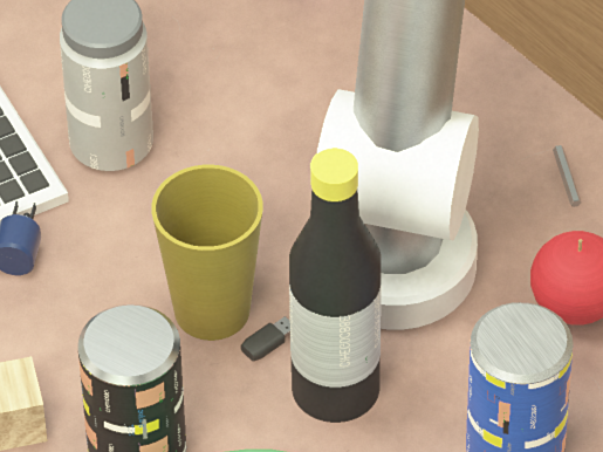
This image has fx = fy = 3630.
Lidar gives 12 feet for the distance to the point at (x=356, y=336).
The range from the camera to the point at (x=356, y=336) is 12 feet.
